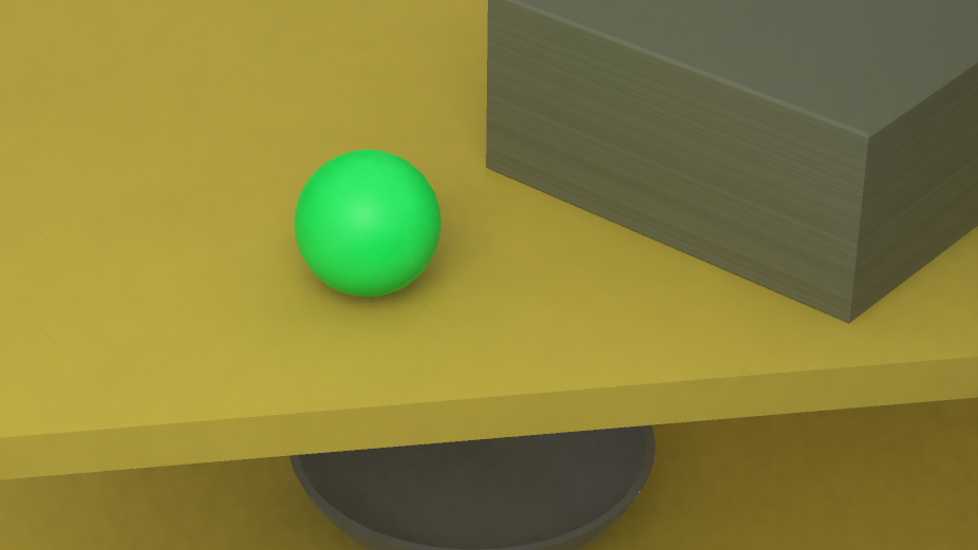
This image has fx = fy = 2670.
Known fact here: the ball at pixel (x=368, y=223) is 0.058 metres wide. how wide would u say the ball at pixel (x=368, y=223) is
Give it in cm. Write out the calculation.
True size ≈ 5.8 cm (as stated)
So the width is 5.8 cm.
